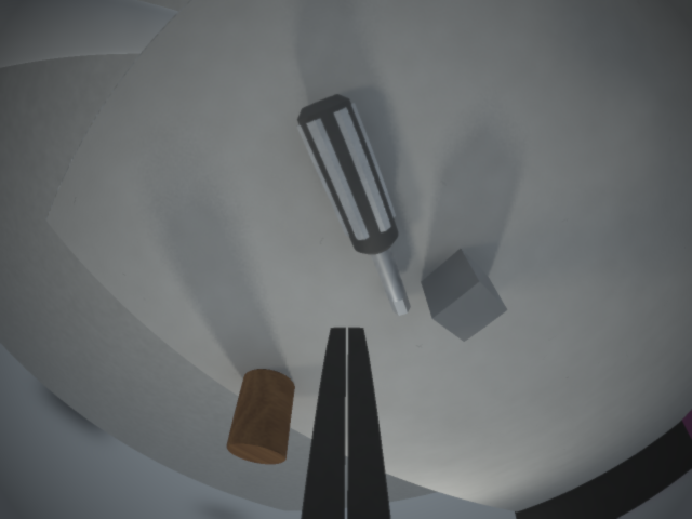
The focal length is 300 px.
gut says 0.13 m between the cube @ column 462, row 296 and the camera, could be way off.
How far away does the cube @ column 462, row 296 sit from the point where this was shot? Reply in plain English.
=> The cube @ column 462, row 296 is at a depth of 0.117 m.
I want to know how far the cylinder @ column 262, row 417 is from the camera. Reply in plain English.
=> The depth of the cylinder @ column 262, row 417 is 0.154 m.
